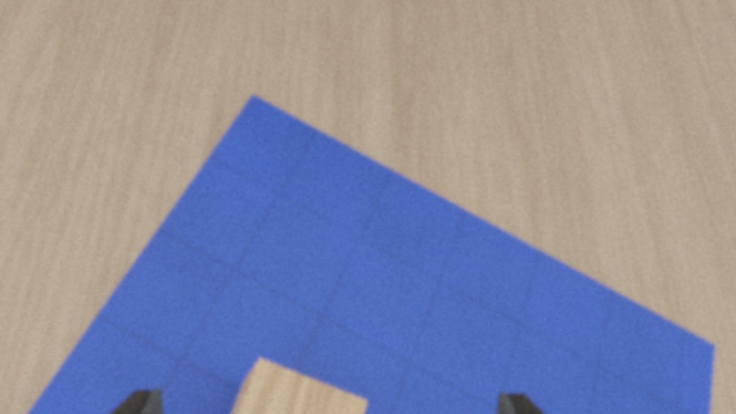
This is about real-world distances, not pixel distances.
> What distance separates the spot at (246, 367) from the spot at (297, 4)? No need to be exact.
10 inches
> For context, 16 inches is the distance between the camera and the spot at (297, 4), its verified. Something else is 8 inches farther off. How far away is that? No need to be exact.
24 inches
